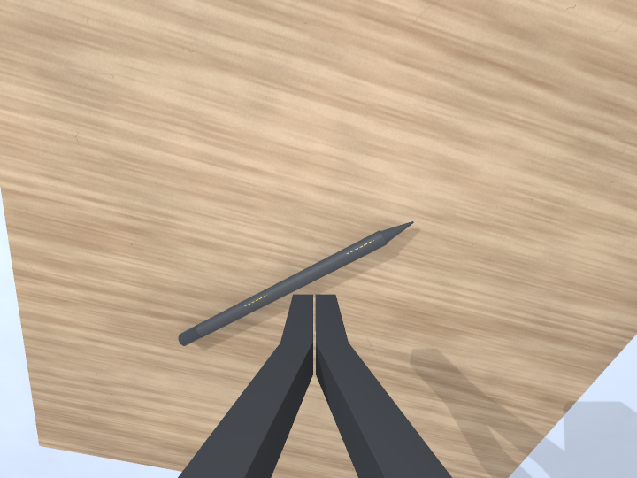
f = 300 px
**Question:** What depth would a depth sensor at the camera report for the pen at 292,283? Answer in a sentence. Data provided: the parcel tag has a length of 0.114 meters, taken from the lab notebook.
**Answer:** Its depth is about 0.156 meters.

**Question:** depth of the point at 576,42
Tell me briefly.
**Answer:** Around 0.119 meters.

